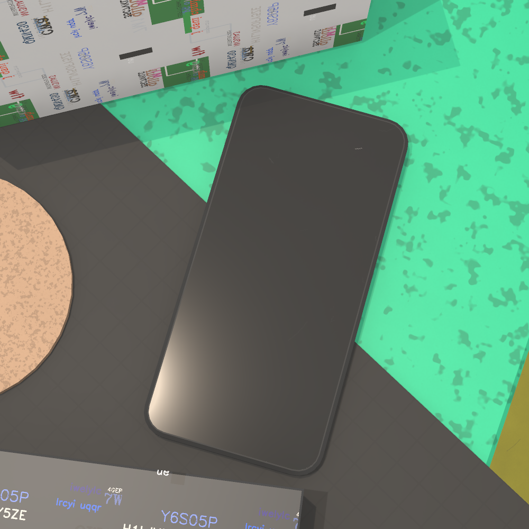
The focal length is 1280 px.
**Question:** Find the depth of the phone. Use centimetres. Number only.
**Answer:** 50.6

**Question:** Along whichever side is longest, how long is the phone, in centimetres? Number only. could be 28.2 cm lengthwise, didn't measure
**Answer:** 14.8

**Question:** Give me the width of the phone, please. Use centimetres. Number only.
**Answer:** 7.2

